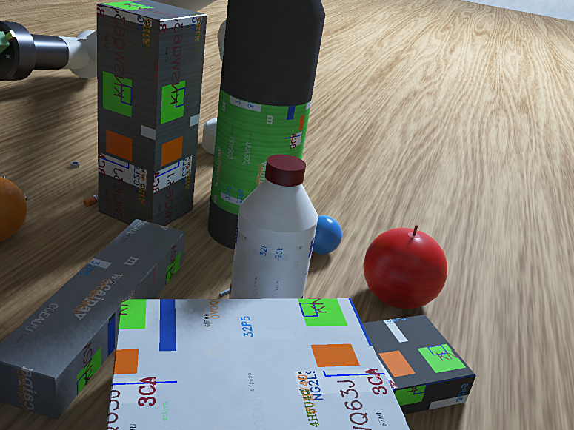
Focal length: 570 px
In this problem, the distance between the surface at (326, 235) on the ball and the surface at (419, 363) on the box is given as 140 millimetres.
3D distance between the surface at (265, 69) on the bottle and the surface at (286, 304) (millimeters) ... 161
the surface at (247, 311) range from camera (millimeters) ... 303
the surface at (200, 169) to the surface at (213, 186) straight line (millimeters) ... 131
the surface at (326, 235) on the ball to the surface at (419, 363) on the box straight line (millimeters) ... 140
